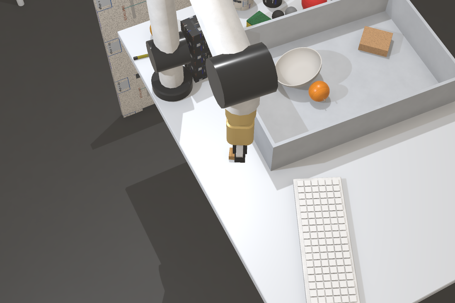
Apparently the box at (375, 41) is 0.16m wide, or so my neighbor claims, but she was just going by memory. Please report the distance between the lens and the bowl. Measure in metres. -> 1.9m
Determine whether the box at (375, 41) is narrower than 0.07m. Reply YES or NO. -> NO
